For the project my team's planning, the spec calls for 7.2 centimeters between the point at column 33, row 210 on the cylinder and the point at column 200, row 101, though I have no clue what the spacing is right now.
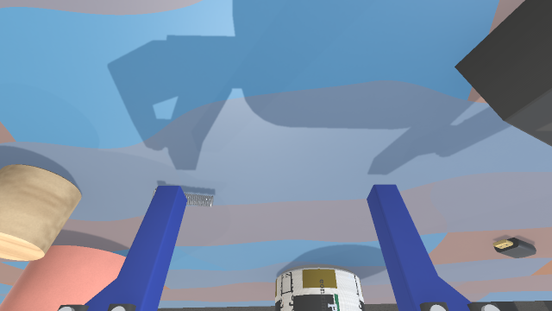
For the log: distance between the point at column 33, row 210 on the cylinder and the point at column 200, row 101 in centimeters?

It's about 9.3 cm.

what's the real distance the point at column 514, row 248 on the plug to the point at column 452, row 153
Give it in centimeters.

That's roughly 10.9 cm.

